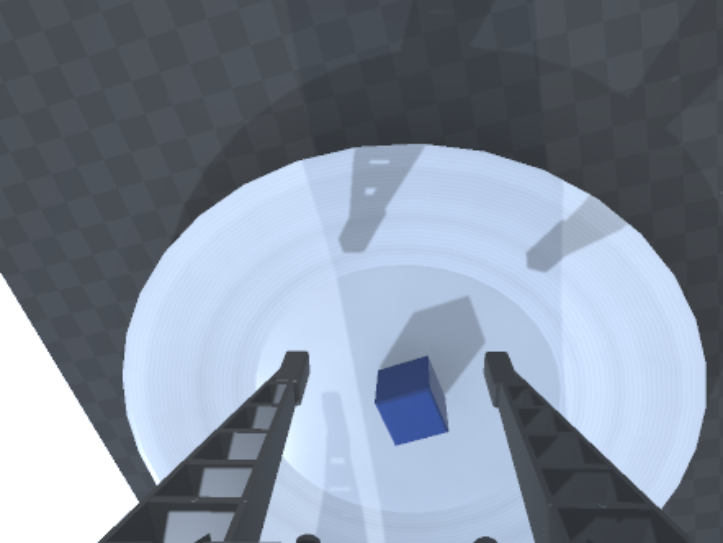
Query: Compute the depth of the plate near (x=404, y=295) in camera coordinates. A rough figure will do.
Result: 20 cm from the camera.
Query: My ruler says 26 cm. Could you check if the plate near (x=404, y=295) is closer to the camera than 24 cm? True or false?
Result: false
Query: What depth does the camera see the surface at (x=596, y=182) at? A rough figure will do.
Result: 23 cm.
